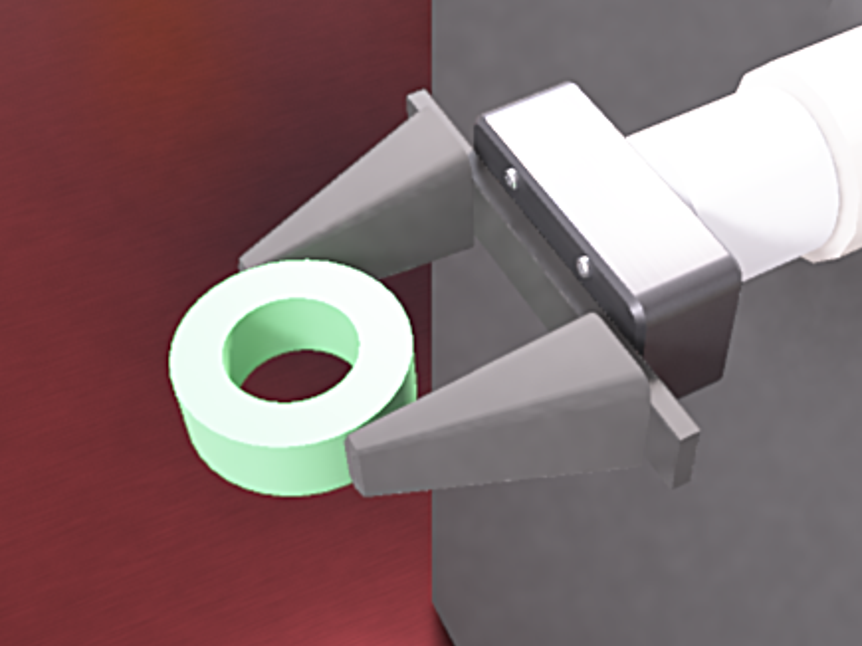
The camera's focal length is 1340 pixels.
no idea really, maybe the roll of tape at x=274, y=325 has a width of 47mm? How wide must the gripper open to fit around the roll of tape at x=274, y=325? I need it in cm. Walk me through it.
Depth ≈ 30.4 cm
Edge pixels: (185, 413), (410, 342)
Size in pixels = √((410 - 185)² + (413 - 342)²) = 236 px
Actual size = depth · size in pixels / focal length = 30.4 · 236 / 1340 = 5.4 cm
